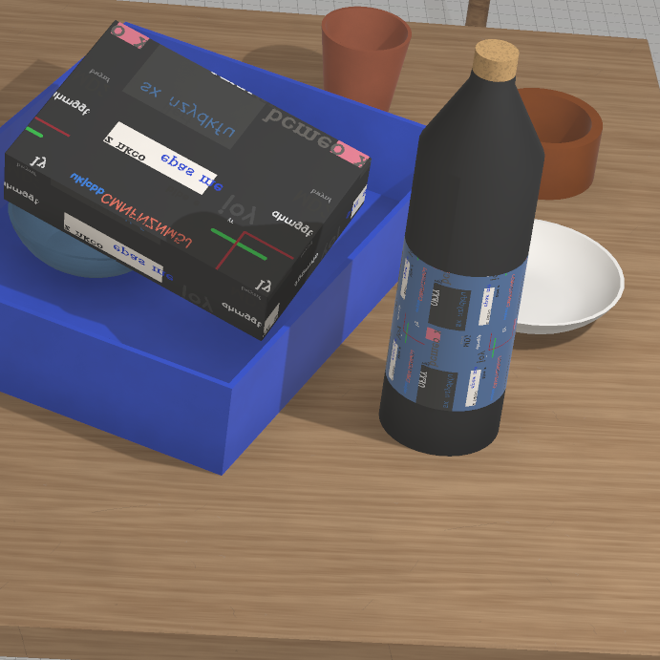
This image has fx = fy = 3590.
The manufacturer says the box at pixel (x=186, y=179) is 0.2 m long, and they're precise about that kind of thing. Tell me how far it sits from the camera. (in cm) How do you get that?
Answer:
True size ~ 20.0 cm, as given
Edges: (48, 101), (325, 254)
Size in the image = sqrt((325 - 48)**2 + (254 - 101)**2) = 316 px
Depth = focal length * true size / size in the image = 3590 * 20.0 / 316 = 227.2 cm
